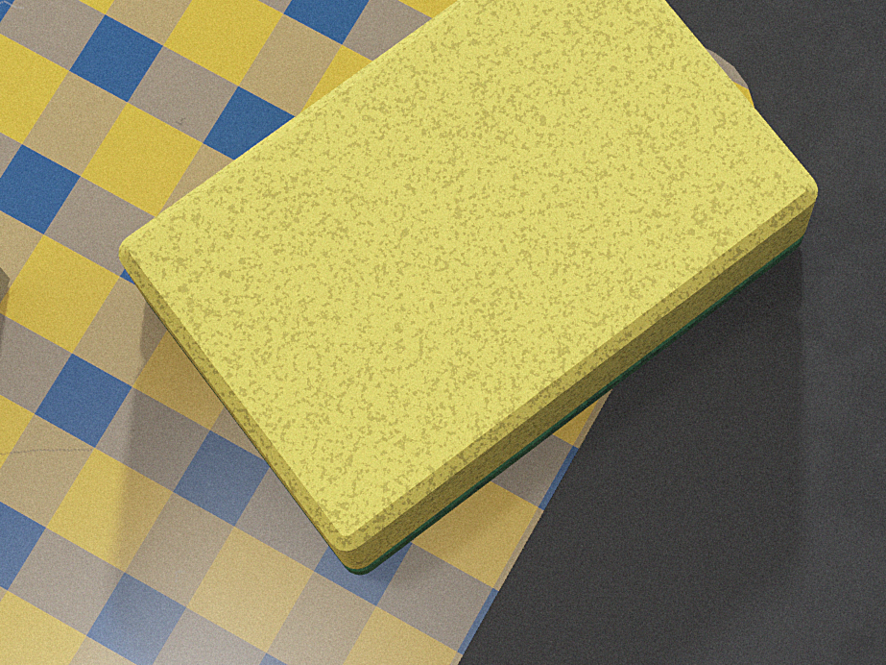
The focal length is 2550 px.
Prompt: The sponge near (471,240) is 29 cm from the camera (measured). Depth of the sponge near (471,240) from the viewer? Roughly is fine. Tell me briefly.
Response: 29 cm from the camera.

